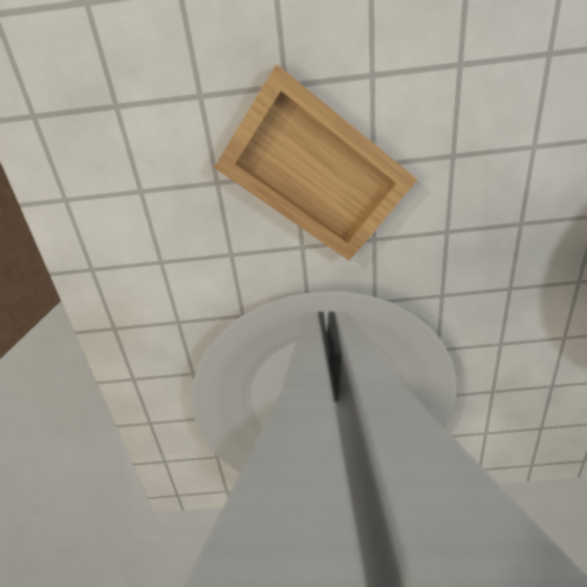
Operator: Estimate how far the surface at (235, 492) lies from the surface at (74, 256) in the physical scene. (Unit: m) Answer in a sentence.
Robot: As the crow flies, the surface at (74, 256) to the surface at (235, 492) is 0.23 meters.
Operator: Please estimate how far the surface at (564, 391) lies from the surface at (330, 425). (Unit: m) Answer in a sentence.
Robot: As the crow flies, the surface at (564, 391) to the surface at (330, 425) is 0.308 meters.
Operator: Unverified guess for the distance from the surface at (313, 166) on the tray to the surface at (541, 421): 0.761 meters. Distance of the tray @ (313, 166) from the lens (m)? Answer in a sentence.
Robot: Seen from the camera, the tray @ (313, 166) lies at a depth of 0.212 meters.
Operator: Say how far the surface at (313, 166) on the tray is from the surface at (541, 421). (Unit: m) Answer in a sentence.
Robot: A string stretched from the surface at (313, 166) on the tray to the surface at (541, 421) would measure 0.266 meters.
